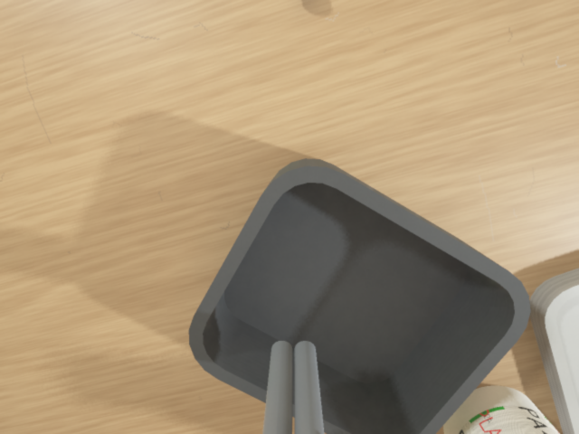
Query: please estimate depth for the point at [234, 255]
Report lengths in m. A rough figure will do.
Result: 0.13 metres
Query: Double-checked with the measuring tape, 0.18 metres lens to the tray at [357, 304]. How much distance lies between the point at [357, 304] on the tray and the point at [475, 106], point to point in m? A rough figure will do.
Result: 0.12 metres
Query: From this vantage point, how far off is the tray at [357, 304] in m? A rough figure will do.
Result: 0.18 metres
